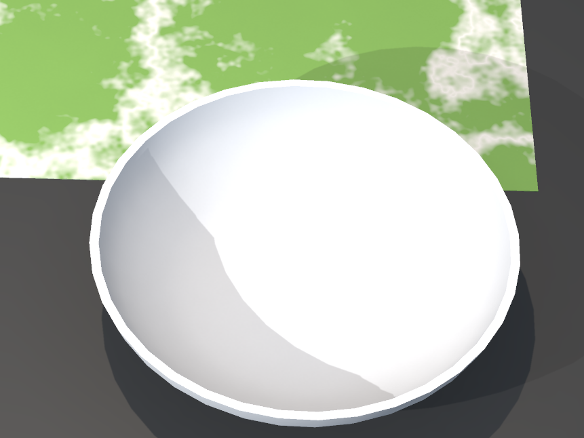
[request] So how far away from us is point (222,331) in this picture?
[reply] ~67.1 cm.
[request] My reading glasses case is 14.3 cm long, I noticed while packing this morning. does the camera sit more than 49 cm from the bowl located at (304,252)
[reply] Yes.
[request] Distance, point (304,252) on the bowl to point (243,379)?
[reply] ~5.7 cm.
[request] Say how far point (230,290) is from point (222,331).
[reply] ~1.7 cm.
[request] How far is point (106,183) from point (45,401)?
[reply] ~7.4 cm.
